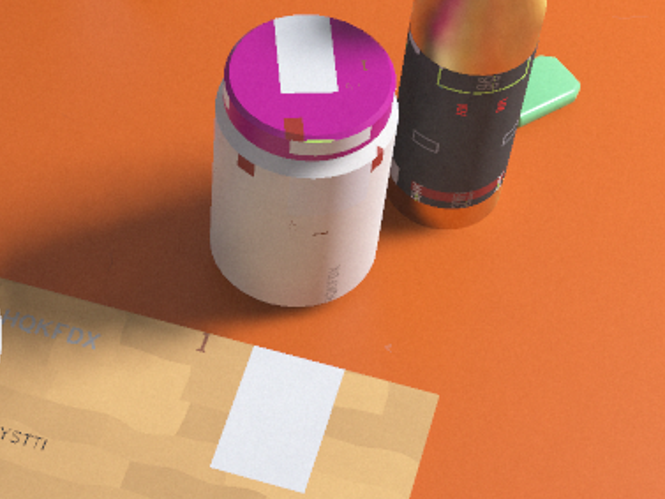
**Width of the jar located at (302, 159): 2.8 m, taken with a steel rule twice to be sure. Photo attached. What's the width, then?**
I think there's been a mix-up: it looks like 2.8 in, not 2.8 m.

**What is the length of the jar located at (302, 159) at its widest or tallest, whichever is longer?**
About 5 in, I think.

